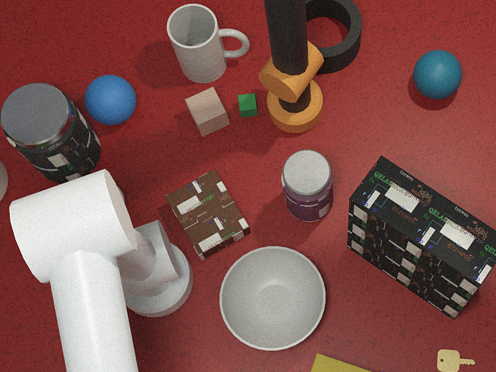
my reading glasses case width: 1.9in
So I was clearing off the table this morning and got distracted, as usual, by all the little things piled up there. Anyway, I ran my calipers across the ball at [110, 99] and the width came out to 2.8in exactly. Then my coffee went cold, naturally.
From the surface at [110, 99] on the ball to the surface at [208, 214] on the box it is 8.5in.
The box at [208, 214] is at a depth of 45.4in.
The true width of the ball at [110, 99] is 2.8in.
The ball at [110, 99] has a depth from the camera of 45.7in.
